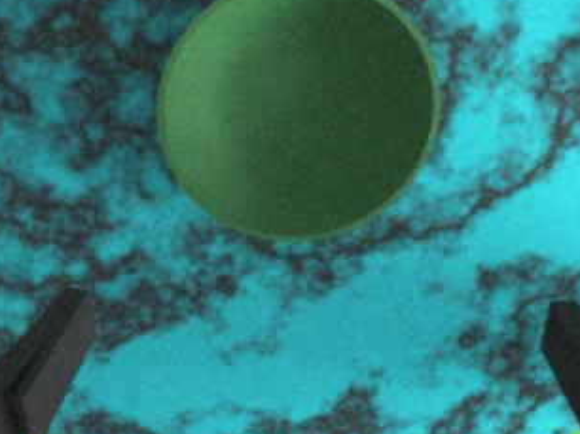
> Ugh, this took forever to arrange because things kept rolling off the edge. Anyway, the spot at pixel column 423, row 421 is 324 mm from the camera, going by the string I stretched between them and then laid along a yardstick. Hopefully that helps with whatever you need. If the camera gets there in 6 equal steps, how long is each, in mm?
54 mm
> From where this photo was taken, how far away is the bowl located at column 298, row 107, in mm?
227 mm
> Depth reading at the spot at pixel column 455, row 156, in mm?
248 mm
